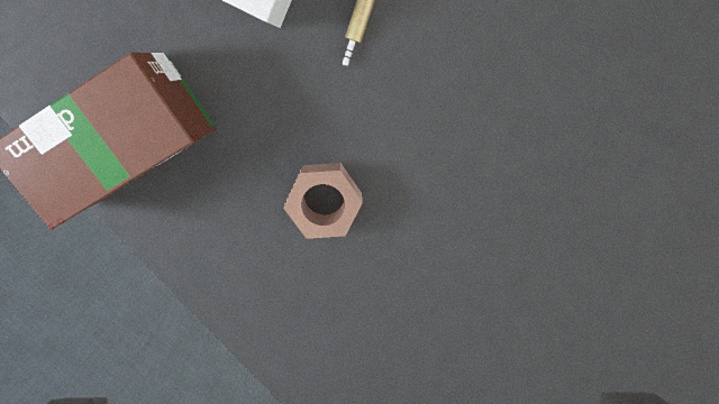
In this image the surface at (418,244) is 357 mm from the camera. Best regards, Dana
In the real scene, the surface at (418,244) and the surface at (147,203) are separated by 194 mm, point to point.
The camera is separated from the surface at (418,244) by 357 mm.
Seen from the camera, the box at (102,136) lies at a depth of 274 mm.
